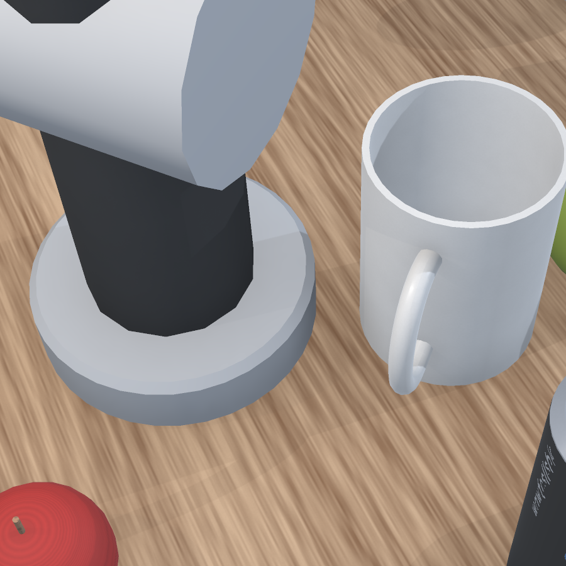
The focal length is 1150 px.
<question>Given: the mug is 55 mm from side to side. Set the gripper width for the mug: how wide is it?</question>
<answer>55 mm</answer>
